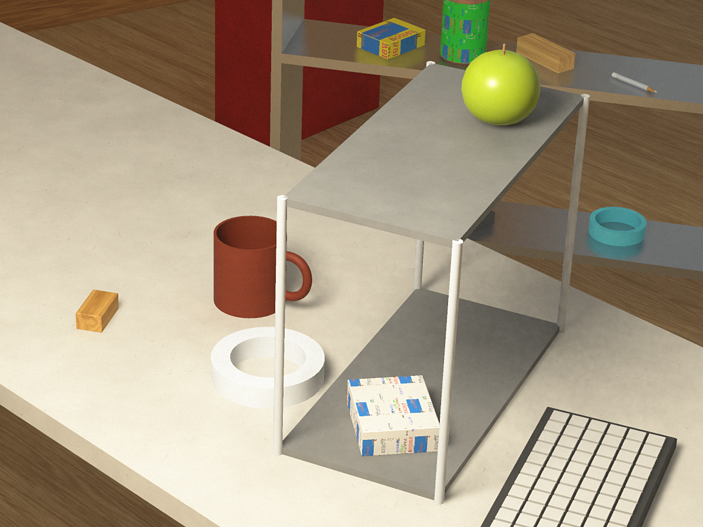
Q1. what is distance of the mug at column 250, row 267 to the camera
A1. approx. 1.93 metres

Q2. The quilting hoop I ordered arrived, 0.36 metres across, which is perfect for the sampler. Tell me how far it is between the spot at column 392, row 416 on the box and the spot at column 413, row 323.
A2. approx. 0.22 metres

